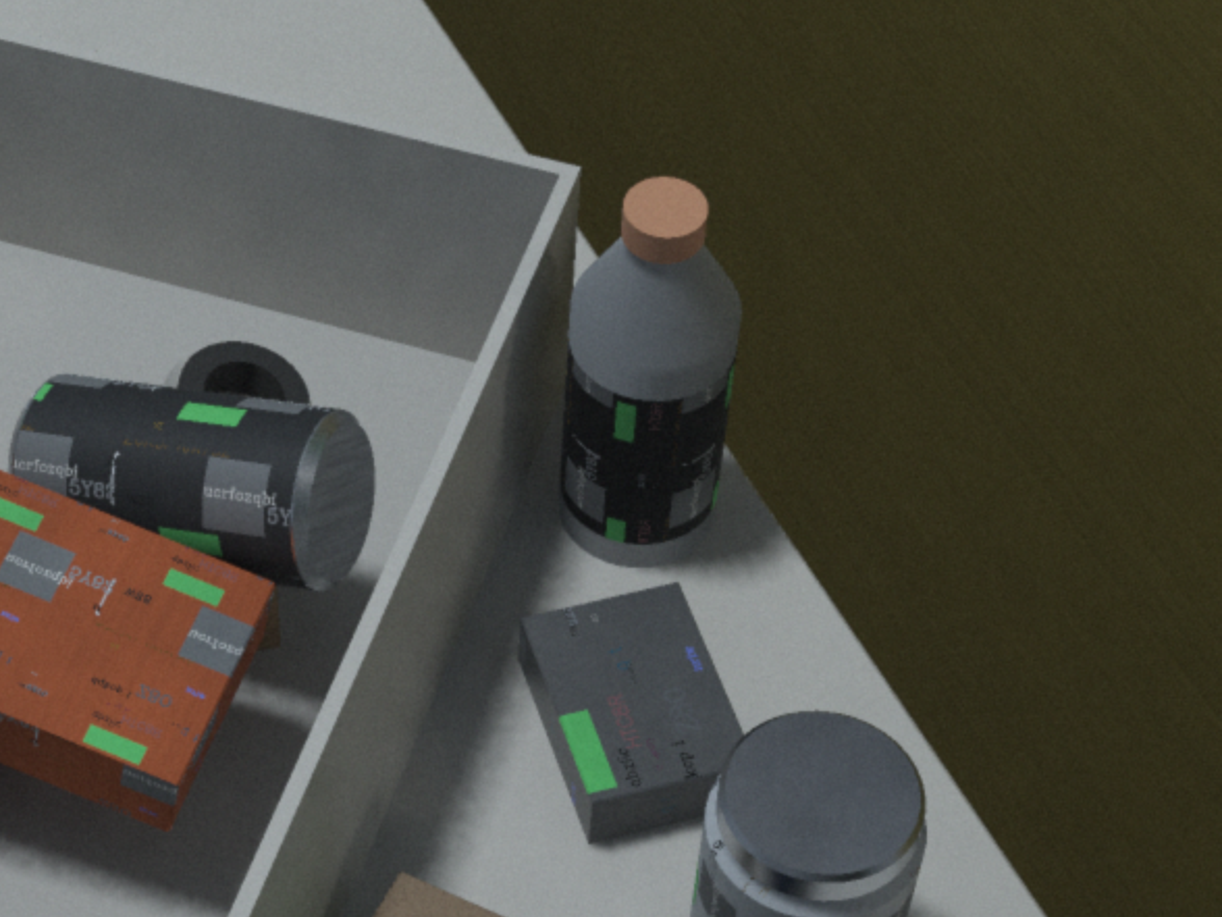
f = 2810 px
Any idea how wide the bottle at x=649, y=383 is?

6.1 cm.

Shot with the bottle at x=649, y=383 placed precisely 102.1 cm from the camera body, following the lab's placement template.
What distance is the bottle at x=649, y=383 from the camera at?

102.1 cm.

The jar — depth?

90.2 cm.

